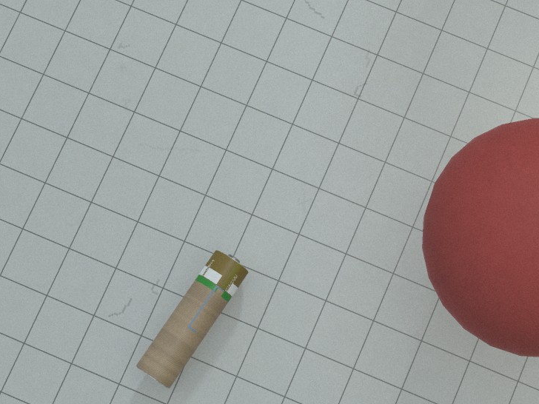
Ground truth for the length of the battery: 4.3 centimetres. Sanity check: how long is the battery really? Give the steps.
True size = 4.3 cm (as stated)
No estimate is needed, so the answer is 4.3 cm.
